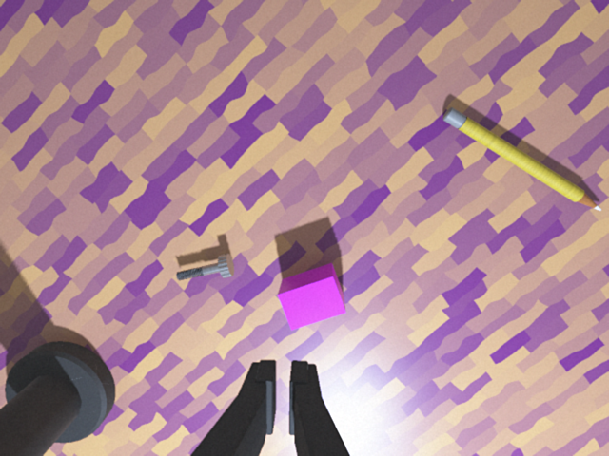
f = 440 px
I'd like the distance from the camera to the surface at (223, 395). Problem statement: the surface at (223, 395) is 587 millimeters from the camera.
The stated value is 587 millimeters.
